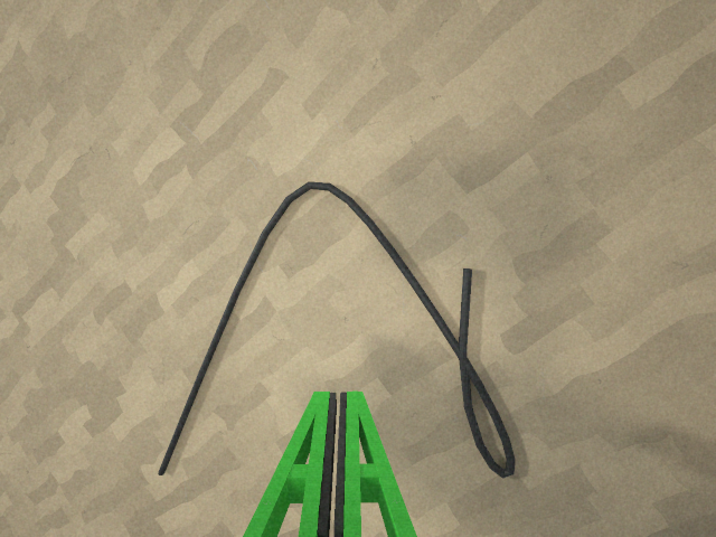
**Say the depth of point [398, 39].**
Looks like 125 mm.

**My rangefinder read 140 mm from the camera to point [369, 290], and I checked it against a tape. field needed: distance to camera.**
The camera is 140 mm from point [369, 290].

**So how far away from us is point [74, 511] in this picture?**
203 mm.

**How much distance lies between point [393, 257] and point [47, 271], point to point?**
203 mm

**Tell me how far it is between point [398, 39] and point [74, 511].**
Straight line: 311 mm.

